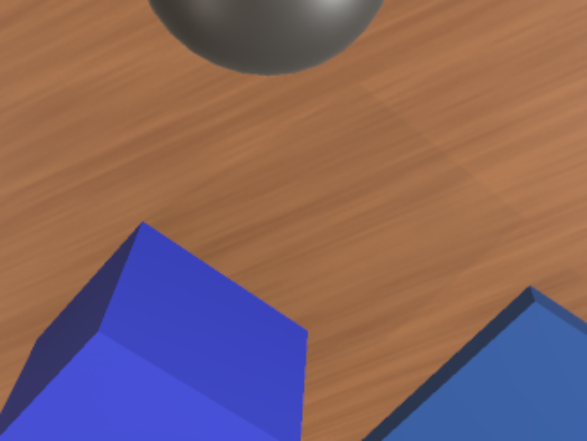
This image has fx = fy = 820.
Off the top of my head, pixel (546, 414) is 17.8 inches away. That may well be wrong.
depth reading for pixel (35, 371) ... 7.3 inches
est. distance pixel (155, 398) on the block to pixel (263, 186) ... 2 inches
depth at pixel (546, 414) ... 8.2 inches
